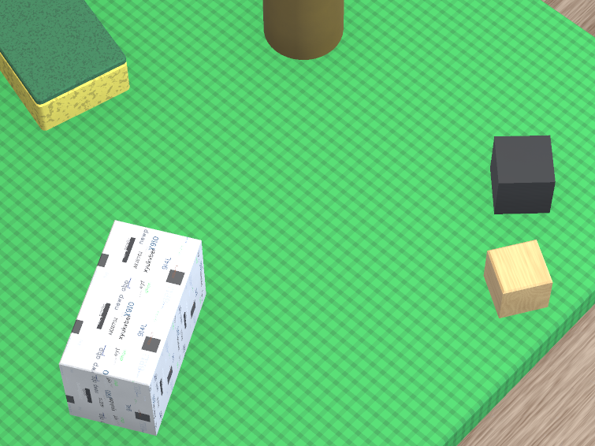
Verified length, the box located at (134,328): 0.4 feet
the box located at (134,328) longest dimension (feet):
0.4
